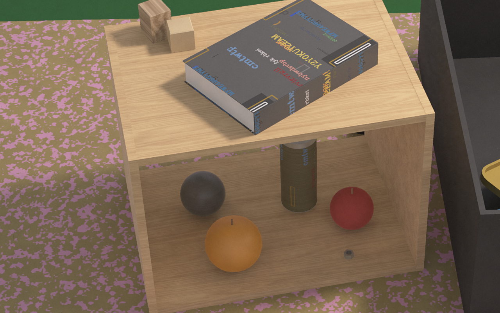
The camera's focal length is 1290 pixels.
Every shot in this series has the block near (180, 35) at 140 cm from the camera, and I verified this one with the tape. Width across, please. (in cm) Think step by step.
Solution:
Depth = 140.0 cm (your figure)
Endpoints: (167, 36), (194, 32)
Apparent size = √((194 - 167)² + (36 - 32)²) = 27 px
True size = depth × apparent size / focal length = 140.0 × 27 / 1290 = 2.9 cm
